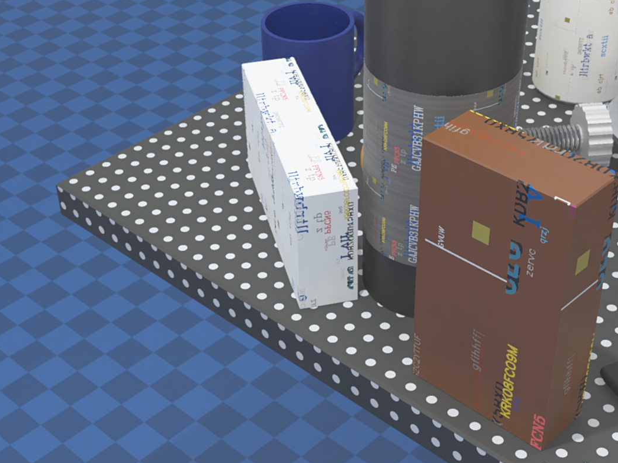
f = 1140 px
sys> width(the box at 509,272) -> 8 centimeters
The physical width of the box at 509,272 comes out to 8 centimeters.
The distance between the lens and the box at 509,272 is 46.4 centimeters.
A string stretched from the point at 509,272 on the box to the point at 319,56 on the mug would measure 25.5 centimeters.
